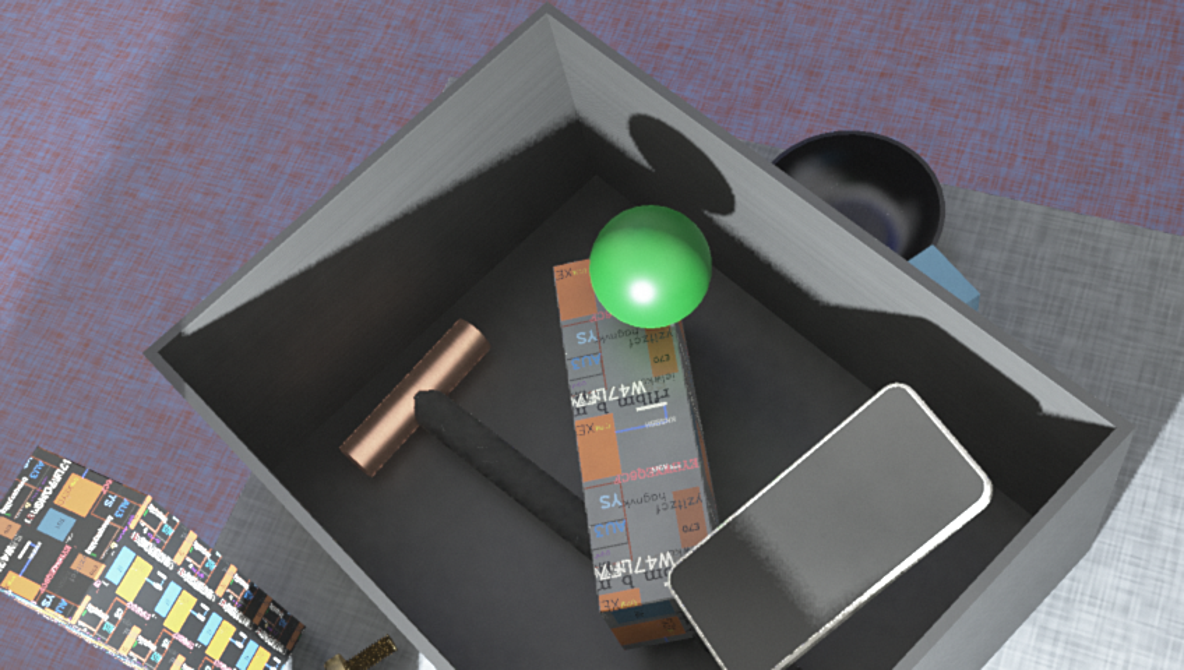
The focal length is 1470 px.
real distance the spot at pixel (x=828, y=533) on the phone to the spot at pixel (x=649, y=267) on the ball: 16.7 cm
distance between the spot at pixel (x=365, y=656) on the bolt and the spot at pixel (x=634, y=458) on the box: 20.2 cm
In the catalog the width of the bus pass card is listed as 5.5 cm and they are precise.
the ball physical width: 6.4 cm
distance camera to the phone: 71 cm
